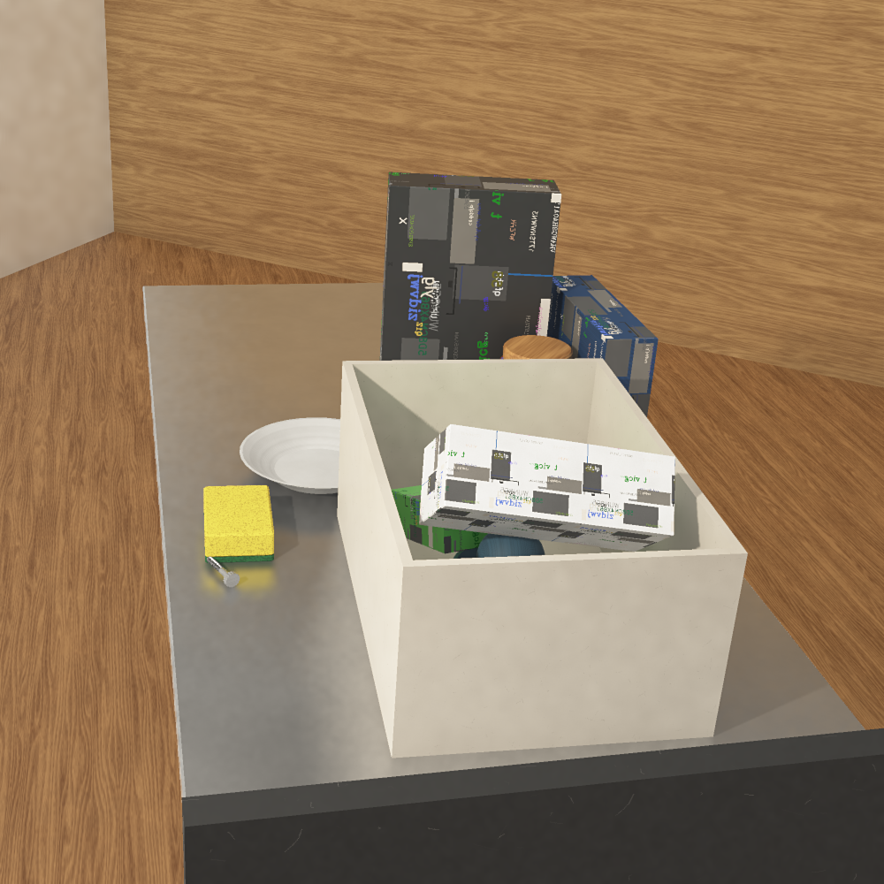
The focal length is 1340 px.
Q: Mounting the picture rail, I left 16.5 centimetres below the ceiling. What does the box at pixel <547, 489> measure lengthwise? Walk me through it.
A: Depth ≈ 104.8 cm
Endpoints: (422, 472), (674, 504)
Apparent size = sqrt((674 - 422)^2 + (504 - 472)^2) = 254 px
Real size = depth * apparent size / focal length = 104.8 * 254 / 1340 = 19.9 cm
